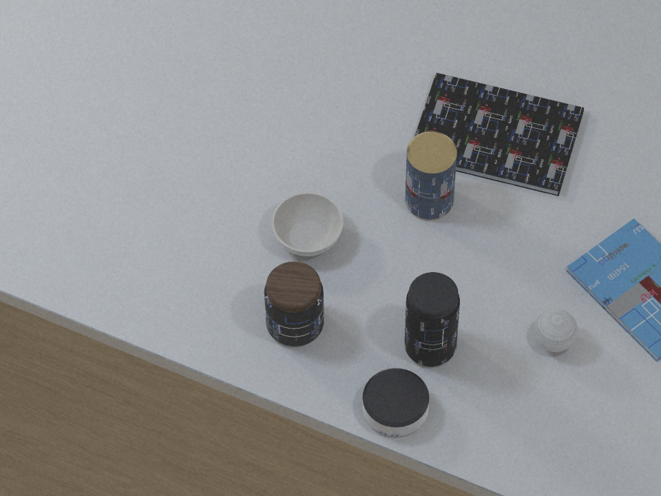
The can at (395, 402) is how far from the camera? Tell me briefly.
Close to 2.96m.
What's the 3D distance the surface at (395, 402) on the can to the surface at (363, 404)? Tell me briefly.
The distance is about 0.04m.
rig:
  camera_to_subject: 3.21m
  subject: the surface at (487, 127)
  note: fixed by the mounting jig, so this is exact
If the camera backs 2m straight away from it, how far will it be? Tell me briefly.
It works out to 5.21m.
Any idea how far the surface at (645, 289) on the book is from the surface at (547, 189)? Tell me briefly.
0.2m
